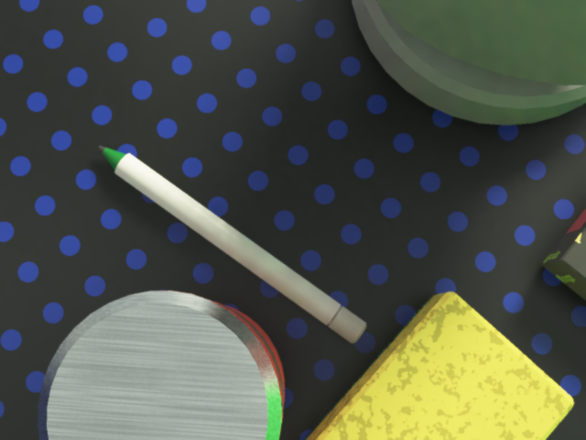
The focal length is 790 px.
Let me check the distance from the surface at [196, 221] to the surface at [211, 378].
Approx. 0.118 m
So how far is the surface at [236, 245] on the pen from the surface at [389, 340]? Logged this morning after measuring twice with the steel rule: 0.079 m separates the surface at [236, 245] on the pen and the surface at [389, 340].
0.079 m
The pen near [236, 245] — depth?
Approx. 0.343 m
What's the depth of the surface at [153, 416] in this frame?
Approx. 0.236 m
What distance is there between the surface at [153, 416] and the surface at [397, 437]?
Approx. 0.111 m
